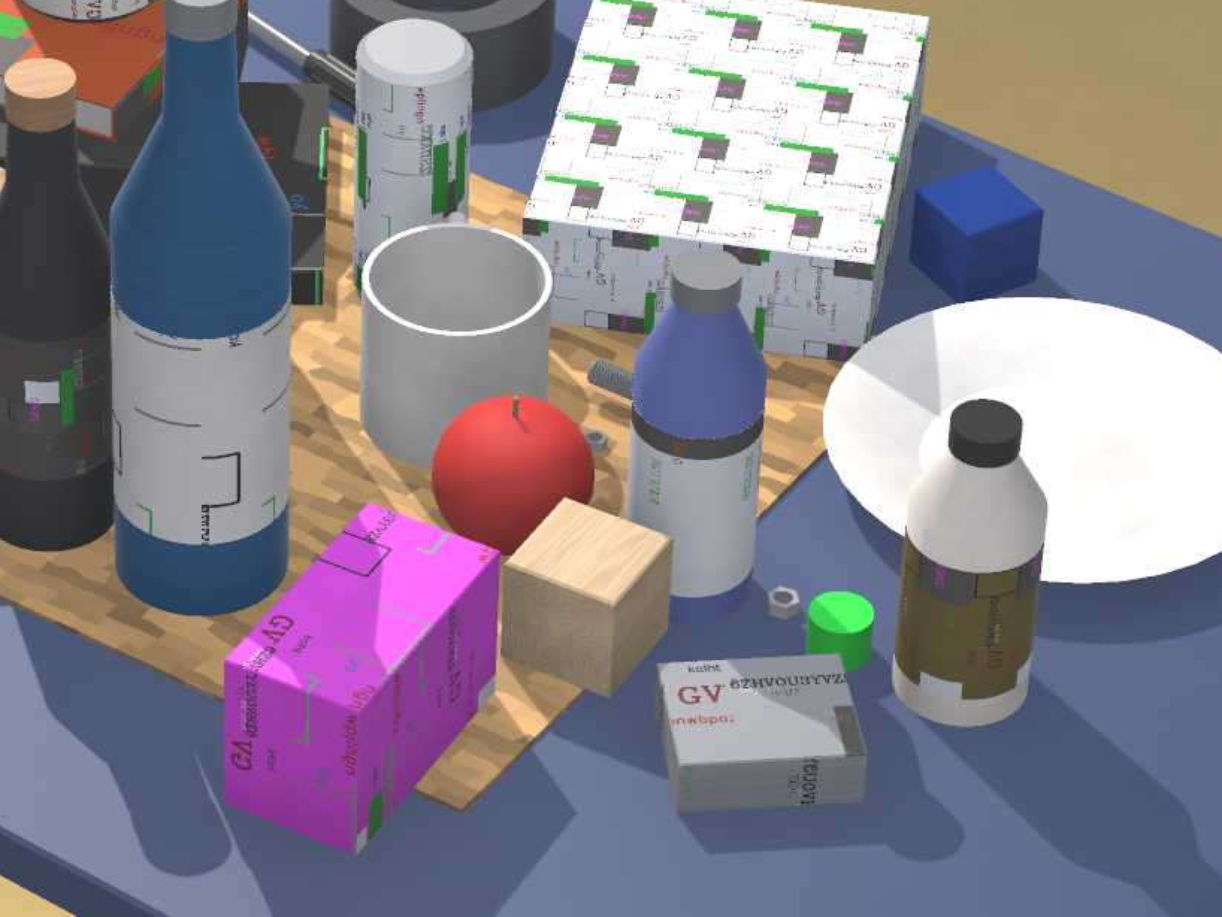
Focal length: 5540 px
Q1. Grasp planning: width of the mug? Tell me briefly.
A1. Probably around 0.3 feet.

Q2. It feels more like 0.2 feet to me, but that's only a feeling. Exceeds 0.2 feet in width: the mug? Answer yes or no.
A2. yes

